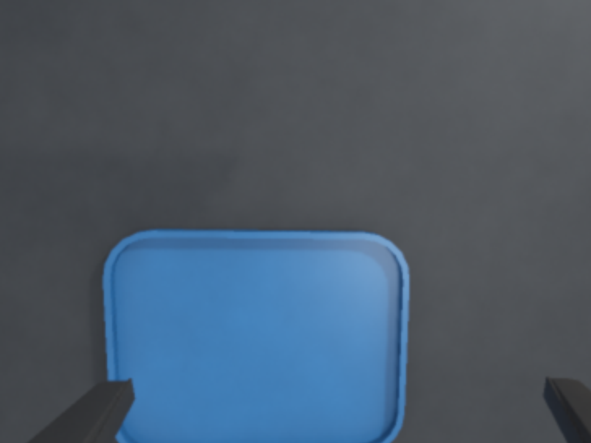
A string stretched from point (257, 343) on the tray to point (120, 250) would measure 10.9 centimeters.
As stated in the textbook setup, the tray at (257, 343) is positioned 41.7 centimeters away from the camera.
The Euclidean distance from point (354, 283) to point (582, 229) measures 17 centimeters.
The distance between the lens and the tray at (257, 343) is 41.7 centimeters.
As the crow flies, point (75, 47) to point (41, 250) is 13.2 centimeters.
